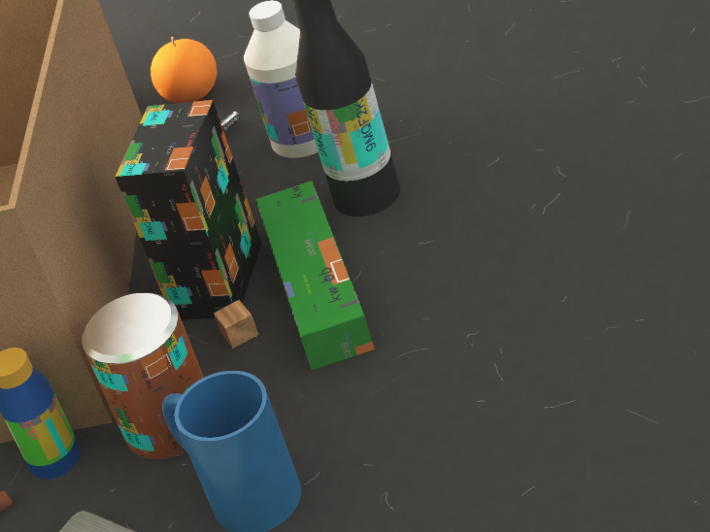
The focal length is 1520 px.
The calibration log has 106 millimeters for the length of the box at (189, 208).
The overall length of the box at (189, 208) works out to 106 millimeters.
